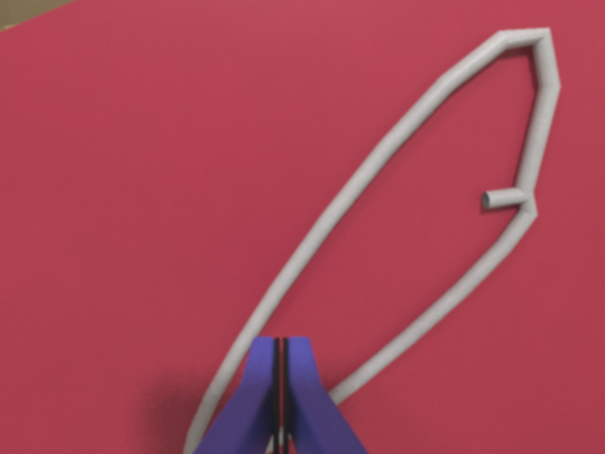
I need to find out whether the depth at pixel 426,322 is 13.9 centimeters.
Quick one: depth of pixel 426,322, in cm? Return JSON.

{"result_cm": 16}

